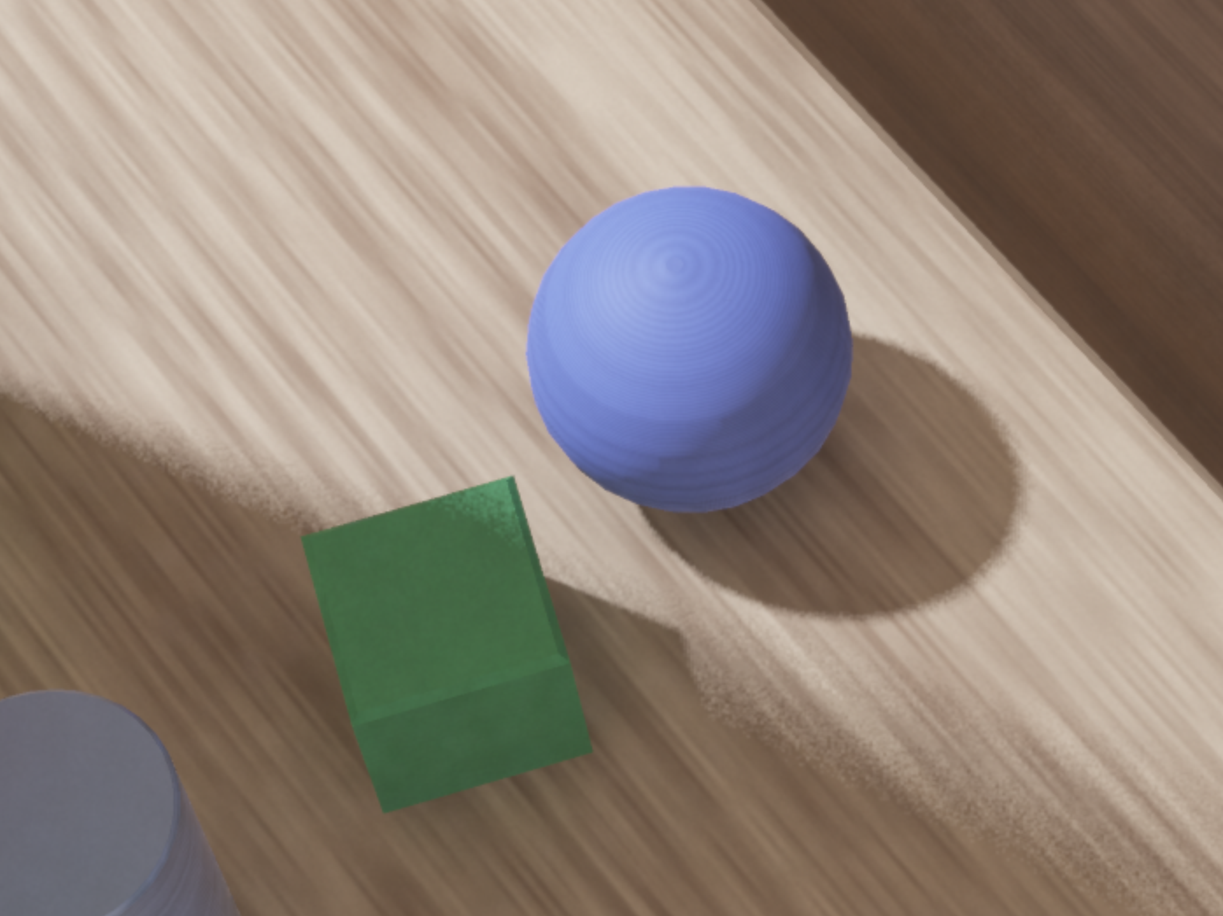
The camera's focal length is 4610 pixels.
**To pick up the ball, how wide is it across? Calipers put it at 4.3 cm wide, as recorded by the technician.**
4.3 cm

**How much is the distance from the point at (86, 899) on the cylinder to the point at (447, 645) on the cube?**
about 6.5 cm

